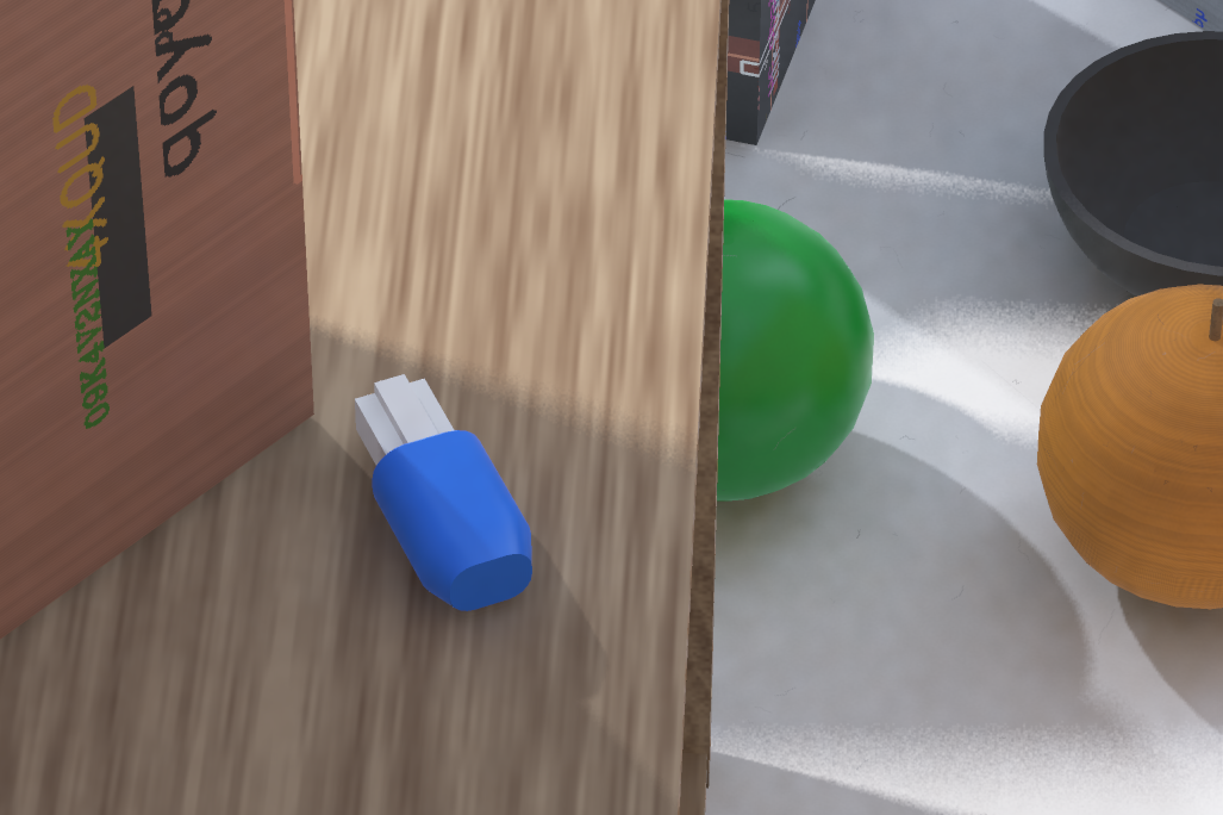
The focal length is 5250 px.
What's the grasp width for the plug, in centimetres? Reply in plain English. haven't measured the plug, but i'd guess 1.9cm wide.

It measures about 1.8cm.

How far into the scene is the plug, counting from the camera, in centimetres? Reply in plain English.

The plug sits about 79cm away.

